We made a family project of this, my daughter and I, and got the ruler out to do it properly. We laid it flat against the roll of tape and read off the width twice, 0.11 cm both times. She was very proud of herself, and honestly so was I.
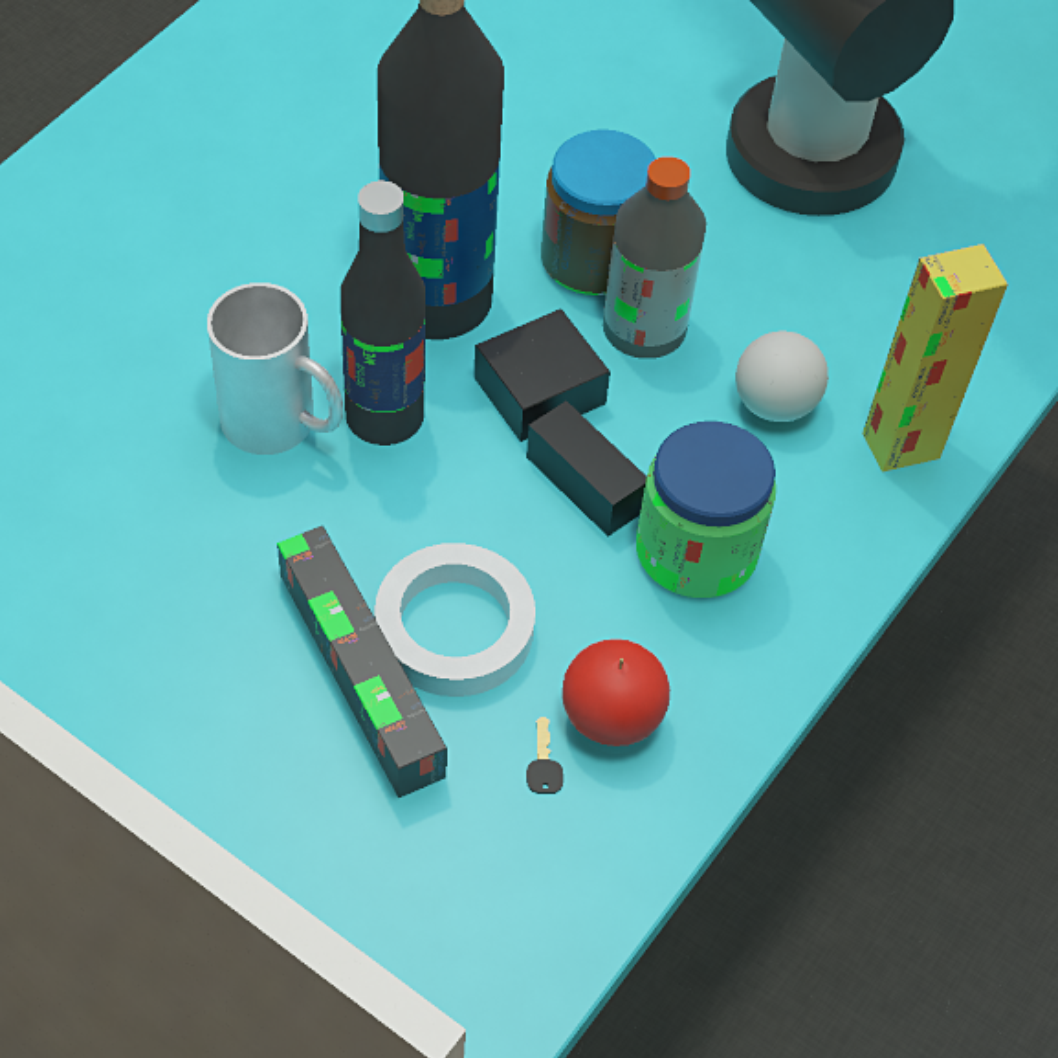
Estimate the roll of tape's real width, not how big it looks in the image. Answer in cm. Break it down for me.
0.11 cm can't be right, so I'll go by the picture.
Depth: about 130.6 cm
Edge pixels: (394, 653), (525, 579)
Apparent size = sqrt((525 - 394)^2 + (653 - 579)^2) = 150 px
Focal length: about 1900 px
Real size = depth * apparent size / focal length = 130.6 * 150 / 1900 = 10.3 cm
